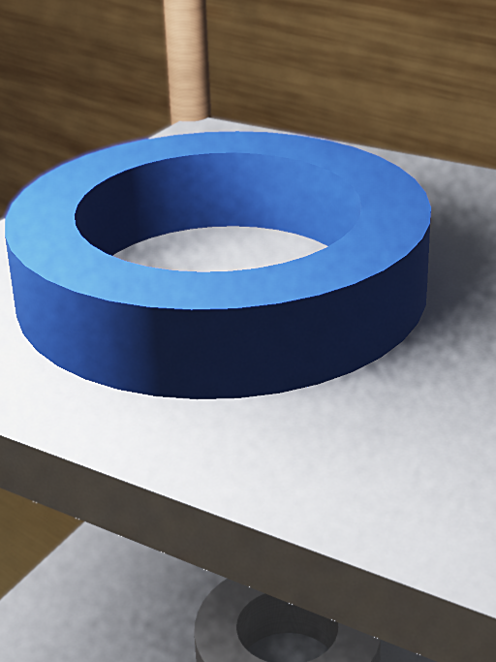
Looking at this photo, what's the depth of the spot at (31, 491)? 26.1 cm
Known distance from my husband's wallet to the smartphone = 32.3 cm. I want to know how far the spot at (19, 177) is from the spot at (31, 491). 109.2 cm
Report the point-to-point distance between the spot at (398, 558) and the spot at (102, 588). 21.2 cm
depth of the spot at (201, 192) 34.2 cm
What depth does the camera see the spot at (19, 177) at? 131.1 cm
